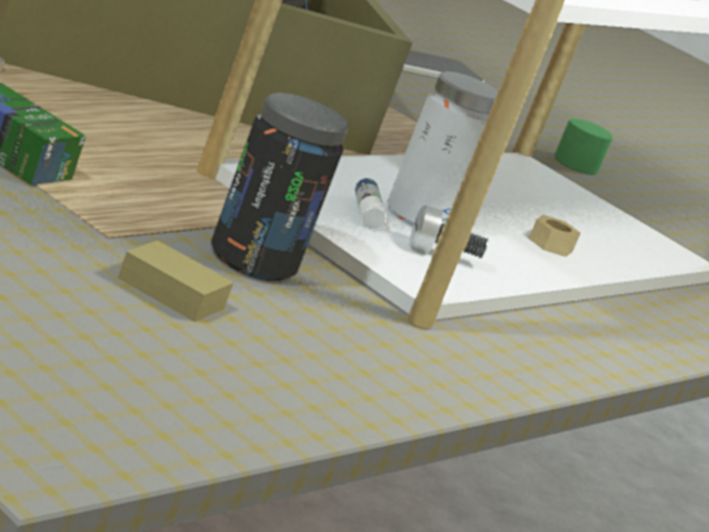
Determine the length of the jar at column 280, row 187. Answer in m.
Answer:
0.14 metres
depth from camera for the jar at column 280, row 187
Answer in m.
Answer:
1.31 metres
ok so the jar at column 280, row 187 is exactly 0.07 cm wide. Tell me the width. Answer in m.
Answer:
0.07 cm can't be right. It looks like about 0.07 metres.
